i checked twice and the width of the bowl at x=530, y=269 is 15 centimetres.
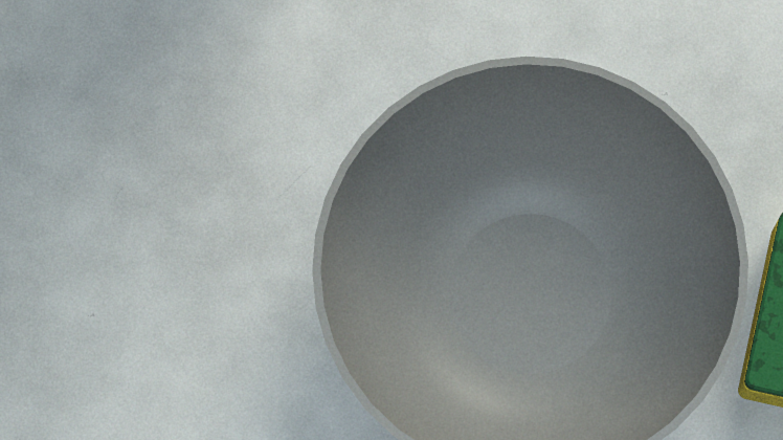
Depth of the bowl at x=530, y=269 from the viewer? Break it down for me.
Real size = 15.0 cm (from the question)
Endpoints: (378, 421), (682, 118)
Apparent size = sqrt((682 - 378)^2 + (421 - 118)^2) = 429 px
Focal length ≈ 1940 px
Distance from the camera = focal length * real size / apparent size = 1940 * 15.0 / 429 = 67.8 cm
